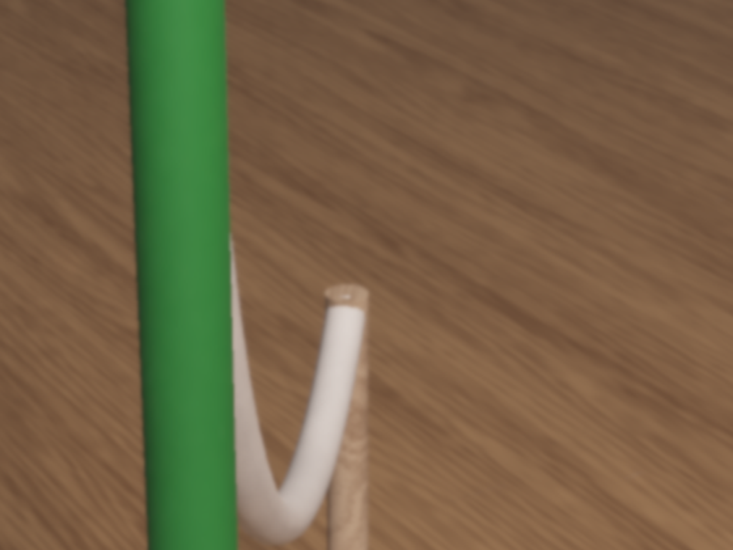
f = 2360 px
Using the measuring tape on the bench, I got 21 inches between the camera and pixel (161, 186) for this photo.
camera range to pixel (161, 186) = 21 inches
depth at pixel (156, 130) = 21 inches
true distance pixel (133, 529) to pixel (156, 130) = 25 inches
